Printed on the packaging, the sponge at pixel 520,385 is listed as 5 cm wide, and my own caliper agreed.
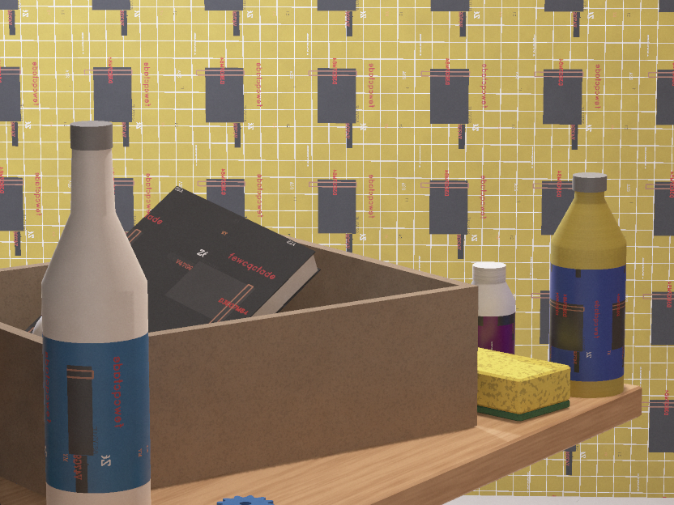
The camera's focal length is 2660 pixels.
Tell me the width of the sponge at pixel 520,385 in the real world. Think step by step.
Physical span ≈ 5.0 cm (as stated)
Answer: 5.0 cm
